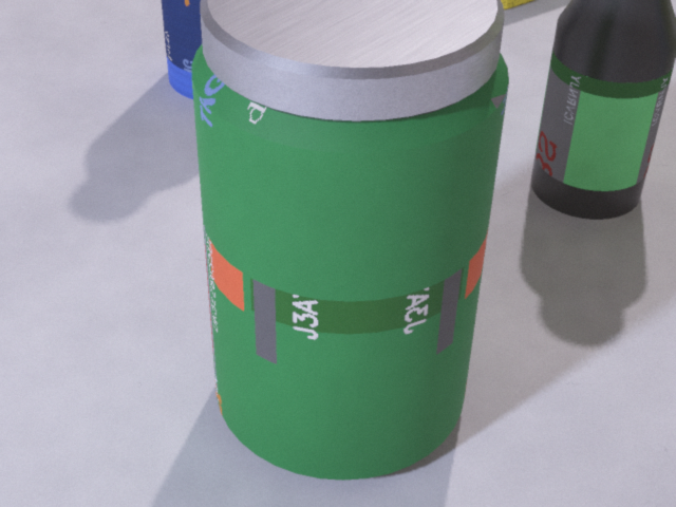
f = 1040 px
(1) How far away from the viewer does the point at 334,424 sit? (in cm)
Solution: 30.8 cm or so.
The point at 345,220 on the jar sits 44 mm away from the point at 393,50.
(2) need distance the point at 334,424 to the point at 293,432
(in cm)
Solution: 1.4 cm
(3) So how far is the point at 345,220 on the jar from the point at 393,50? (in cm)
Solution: It comes to 4.4 cm.
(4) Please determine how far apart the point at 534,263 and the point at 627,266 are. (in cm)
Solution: I get 3.8 cm.
